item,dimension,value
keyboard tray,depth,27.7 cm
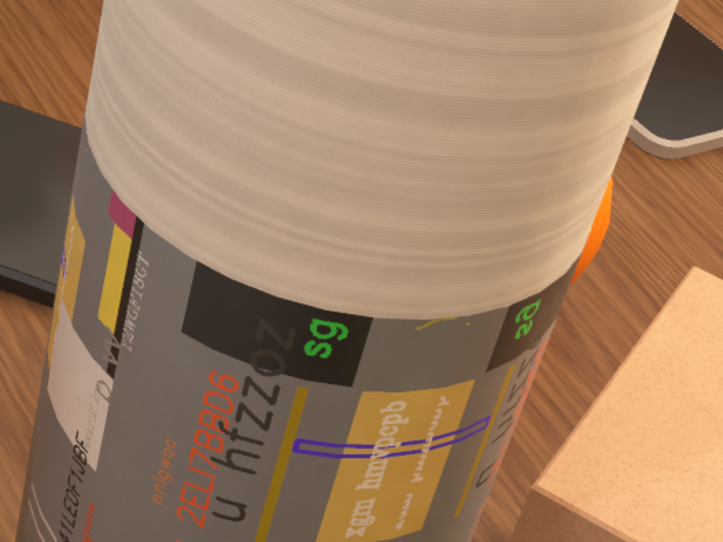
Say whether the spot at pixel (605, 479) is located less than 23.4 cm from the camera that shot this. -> no
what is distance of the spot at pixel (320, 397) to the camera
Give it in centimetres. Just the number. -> 27.4
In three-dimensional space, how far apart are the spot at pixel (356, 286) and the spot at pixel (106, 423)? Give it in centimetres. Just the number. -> 5.9
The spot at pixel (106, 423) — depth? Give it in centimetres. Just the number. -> 29.5
